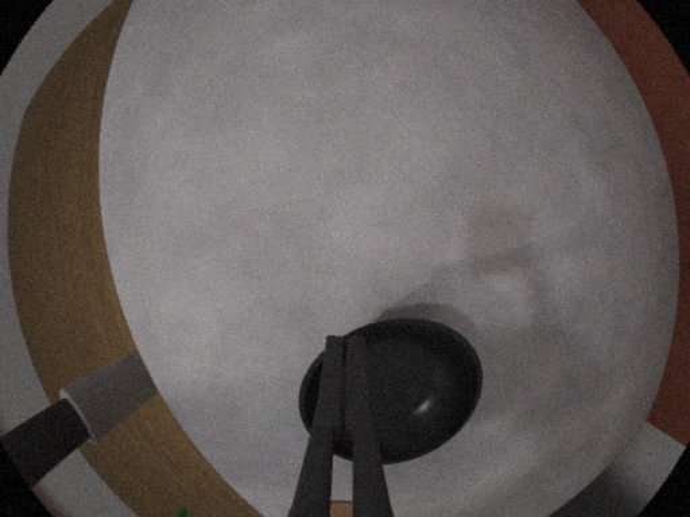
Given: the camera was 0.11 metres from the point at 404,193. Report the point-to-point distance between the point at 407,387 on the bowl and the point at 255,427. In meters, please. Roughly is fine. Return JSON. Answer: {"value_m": 0.1}
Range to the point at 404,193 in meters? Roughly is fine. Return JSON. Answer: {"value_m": 0.11}
